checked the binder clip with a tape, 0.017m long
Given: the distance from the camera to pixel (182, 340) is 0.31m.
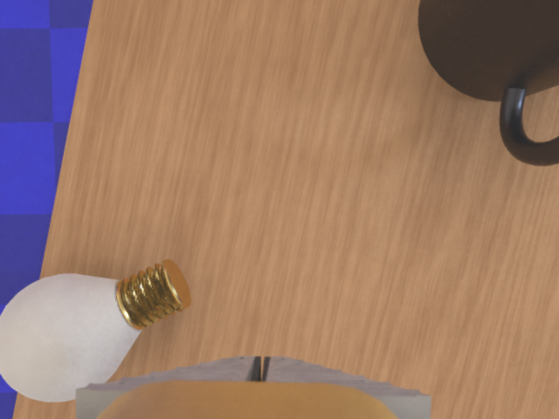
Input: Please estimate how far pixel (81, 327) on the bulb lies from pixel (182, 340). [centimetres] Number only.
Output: 8.1
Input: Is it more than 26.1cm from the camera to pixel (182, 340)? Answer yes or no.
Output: yes
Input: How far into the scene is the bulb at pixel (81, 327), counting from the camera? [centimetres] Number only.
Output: 24.4
